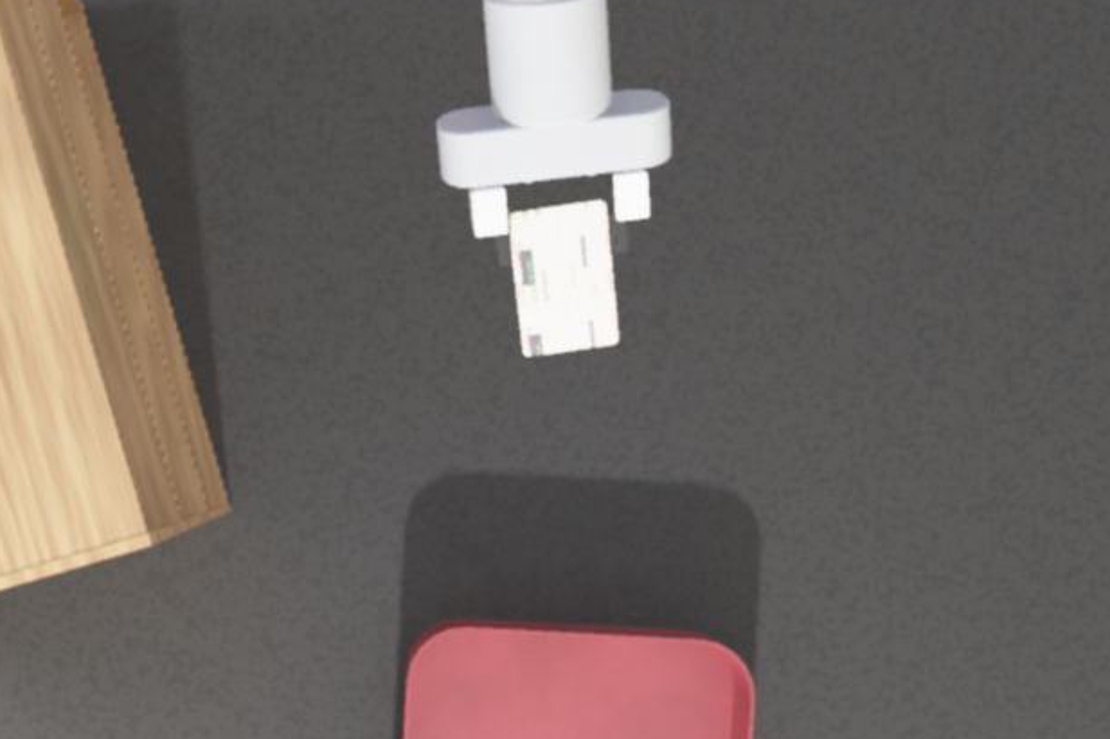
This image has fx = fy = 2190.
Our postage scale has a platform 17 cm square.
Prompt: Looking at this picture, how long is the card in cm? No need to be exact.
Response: About 8 cm.

